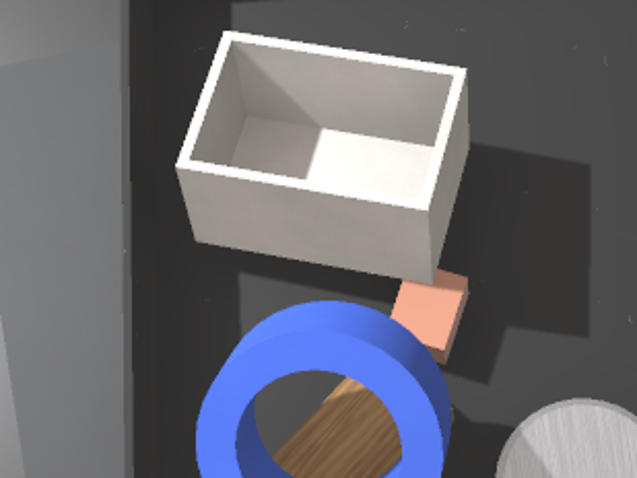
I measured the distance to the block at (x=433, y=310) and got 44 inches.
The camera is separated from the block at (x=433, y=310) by 44 inches.
